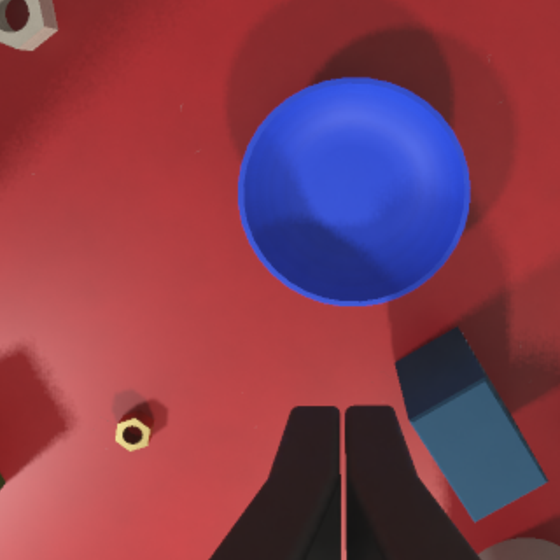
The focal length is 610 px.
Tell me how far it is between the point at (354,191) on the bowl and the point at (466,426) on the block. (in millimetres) 138
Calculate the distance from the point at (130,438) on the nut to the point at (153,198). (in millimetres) 149
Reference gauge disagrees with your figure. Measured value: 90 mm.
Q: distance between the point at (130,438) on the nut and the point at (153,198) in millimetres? 90
